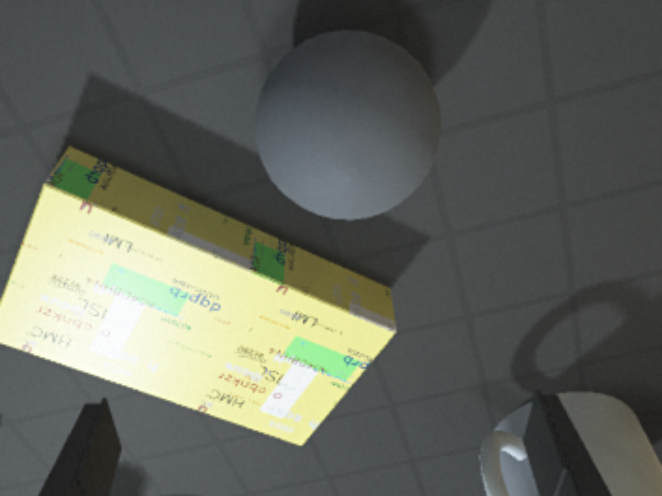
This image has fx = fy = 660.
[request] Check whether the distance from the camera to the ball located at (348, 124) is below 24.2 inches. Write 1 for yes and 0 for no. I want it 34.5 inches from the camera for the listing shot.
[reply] 1
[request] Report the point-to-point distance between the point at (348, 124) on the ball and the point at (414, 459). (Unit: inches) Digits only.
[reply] 10.4
